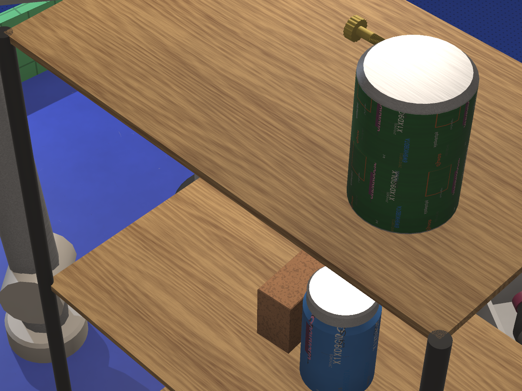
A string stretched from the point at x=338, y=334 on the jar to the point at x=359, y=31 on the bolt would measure 0.24 m.
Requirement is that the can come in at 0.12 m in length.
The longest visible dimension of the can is 0.13 m.
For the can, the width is 0.07 m.
